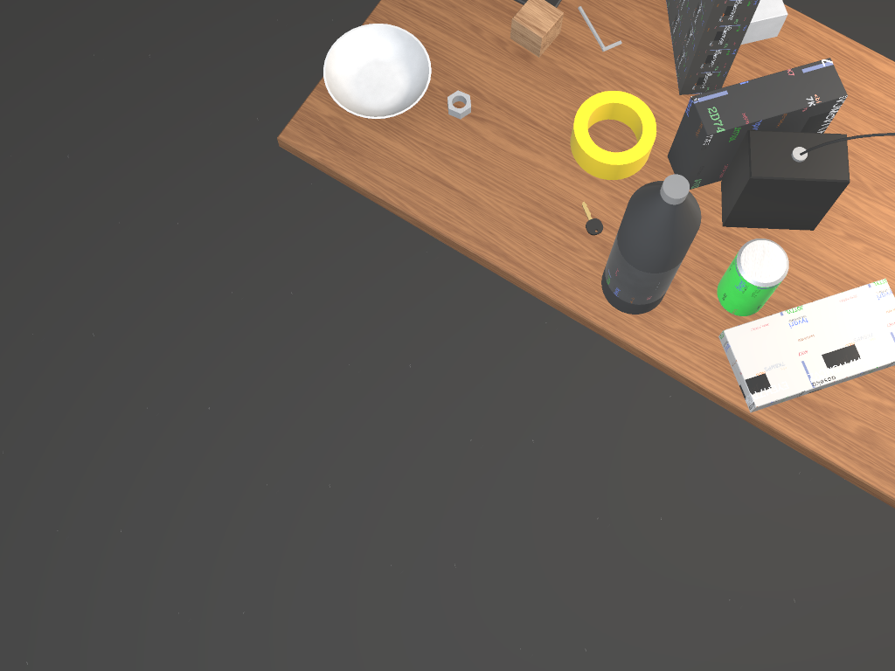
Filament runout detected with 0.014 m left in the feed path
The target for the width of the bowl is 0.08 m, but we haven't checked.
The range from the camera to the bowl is 1.72 m.
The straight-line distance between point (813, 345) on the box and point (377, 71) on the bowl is 0.72 m.
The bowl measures 0.15 m across.
